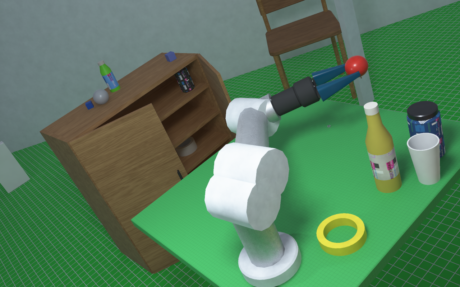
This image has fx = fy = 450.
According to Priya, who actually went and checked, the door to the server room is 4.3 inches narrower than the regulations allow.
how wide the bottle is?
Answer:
2.3 inches
